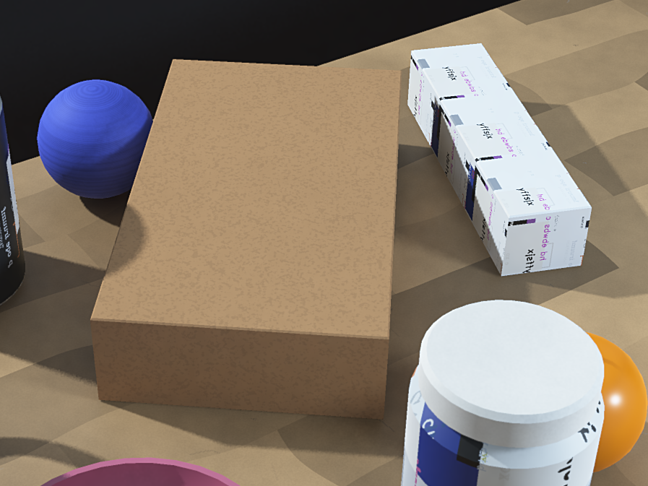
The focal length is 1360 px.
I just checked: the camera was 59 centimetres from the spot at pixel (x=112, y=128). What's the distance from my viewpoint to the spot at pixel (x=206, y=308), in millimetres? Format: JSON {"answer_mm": 499}
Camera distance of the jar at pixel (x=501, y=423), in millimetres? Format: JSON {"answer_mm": 352}
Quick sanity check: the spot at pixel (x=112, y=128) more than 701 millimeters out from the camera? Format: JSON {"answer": false}
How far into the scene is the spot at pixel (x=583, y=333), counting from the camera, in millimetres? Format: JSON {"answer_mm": 378}
